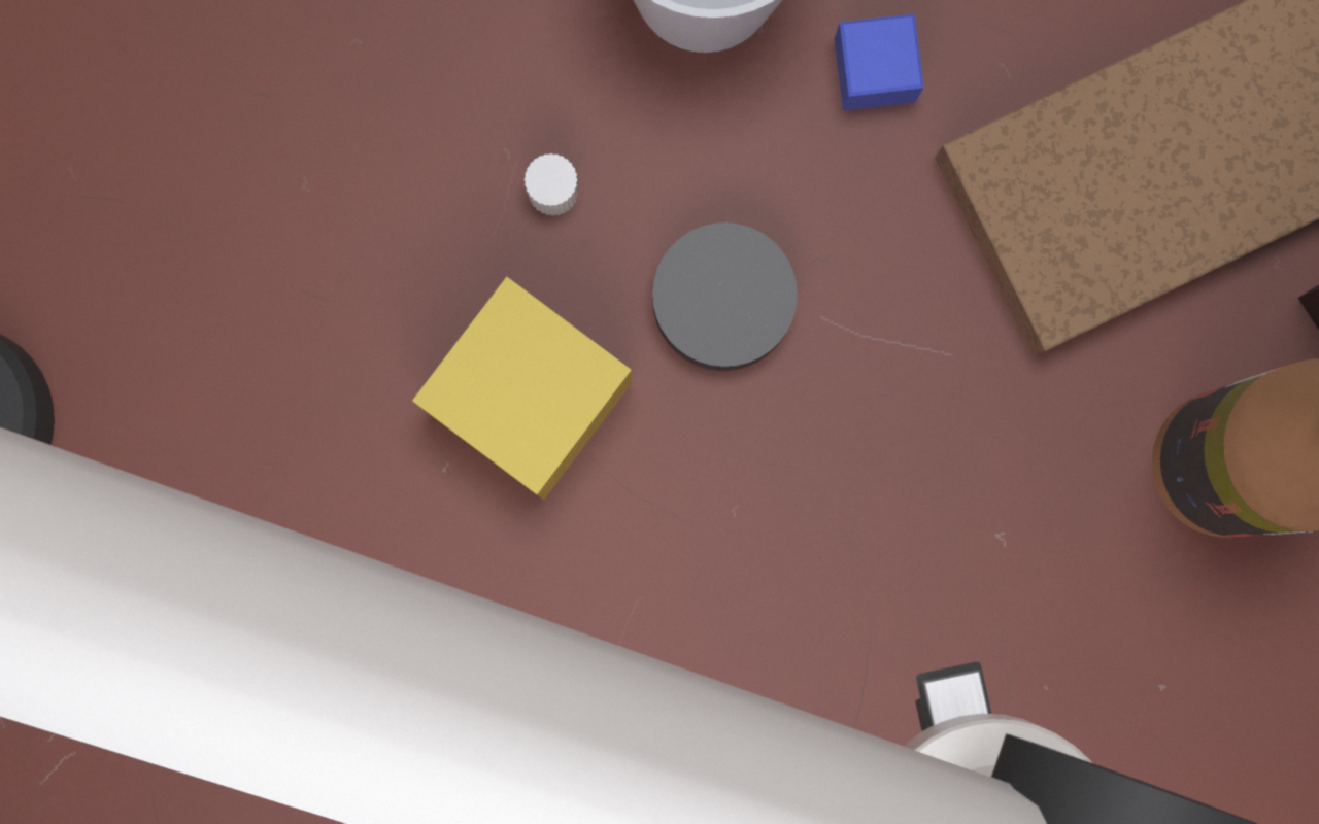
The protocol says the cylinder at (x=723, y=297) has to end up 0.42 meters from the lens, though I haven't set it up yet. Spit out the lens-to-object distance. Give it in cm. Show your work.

True size ≈ 5.7 cm
Opposite edges: (659, 264), (787, 328)
Apparent size = sqrt((787 - 659)^2 + (328 - 264)^2) = 143 px
Focal length ≈ 2250 px
Depth = focal length * true size / apparent size = 2250 * 5.7 / 143 = 89.7 cm
